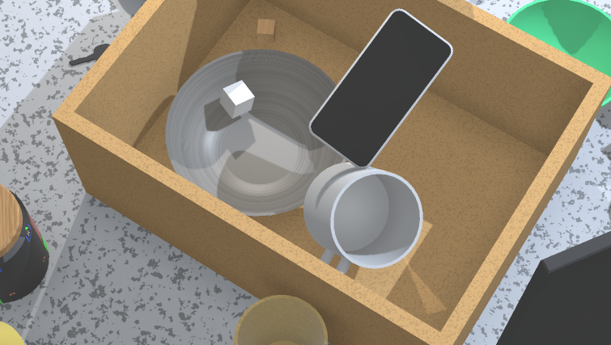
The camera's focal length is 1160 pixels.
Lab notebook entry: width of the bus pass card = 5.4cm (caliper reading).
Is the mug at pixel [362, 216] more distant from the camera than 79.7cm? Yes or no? yes
